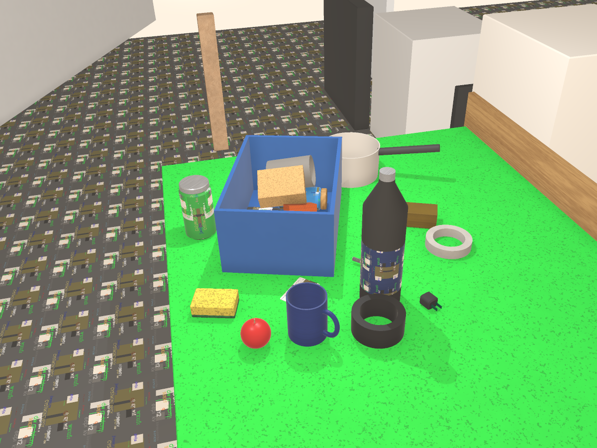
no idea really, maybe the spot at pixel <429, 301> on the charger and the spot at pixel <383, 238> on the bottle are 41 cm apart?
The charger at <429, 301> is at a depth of 119 cm.
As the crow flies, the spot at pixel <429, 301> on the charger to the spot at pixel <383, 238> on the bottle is 19 cm.
